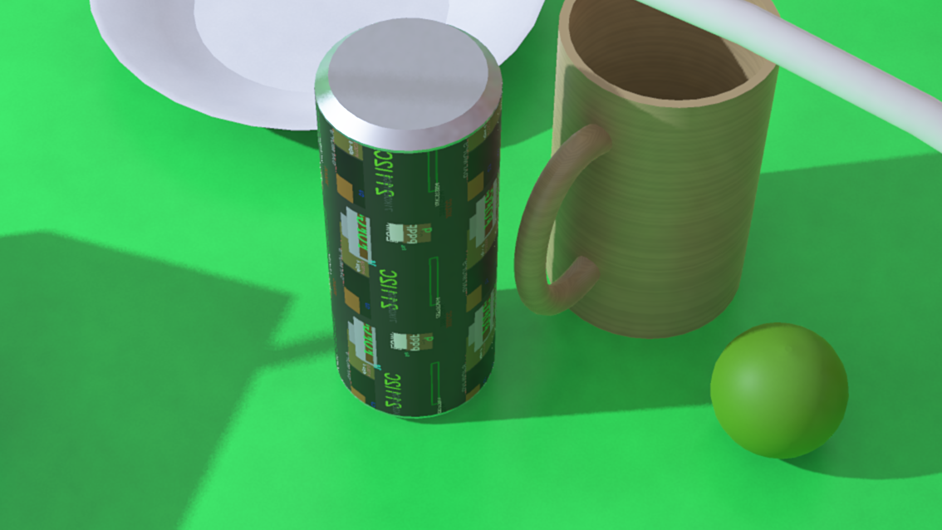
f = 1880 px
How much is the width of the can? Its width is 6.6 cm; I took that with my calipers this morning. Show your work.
True span ≈ 6.6 cm (given)
Answer: 6.6 cm
